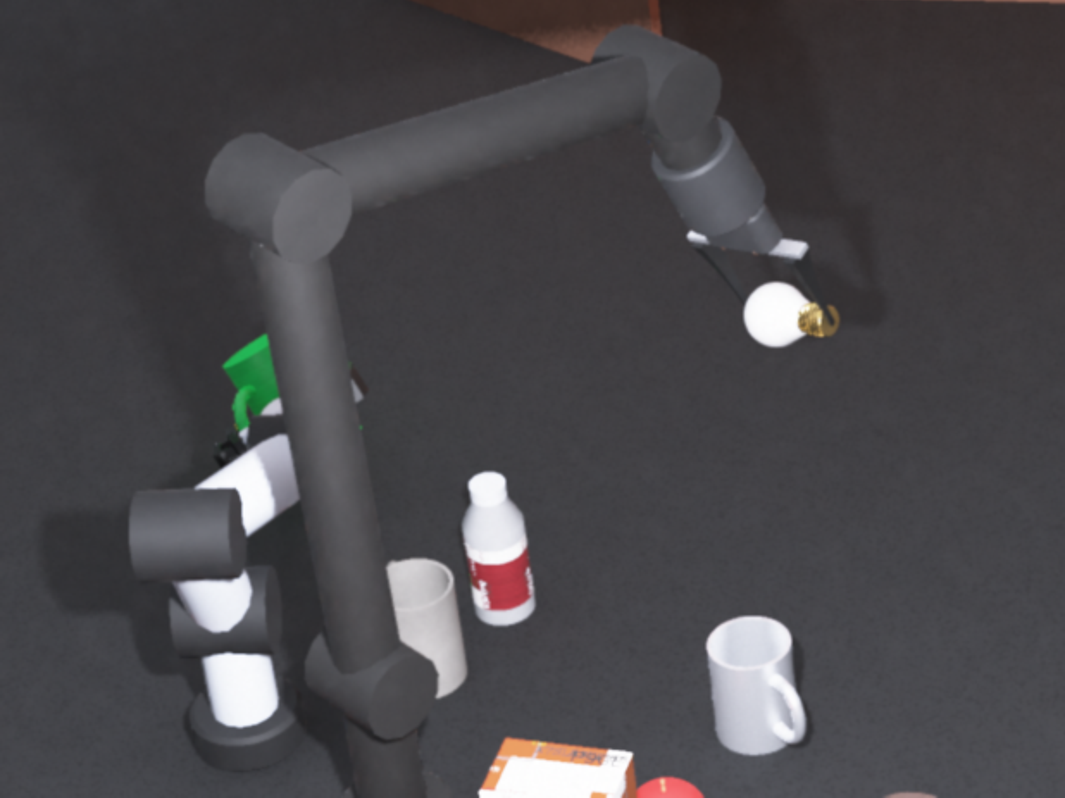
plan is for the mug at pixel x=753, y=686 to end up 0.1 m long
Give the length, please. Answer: It measures roughly 0.11 m.
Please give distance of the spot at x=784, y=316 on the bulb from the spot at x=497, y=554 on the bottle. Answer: Estimated: 0.32 m.
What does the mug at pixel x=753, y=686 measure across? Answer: 0.07 m or so.
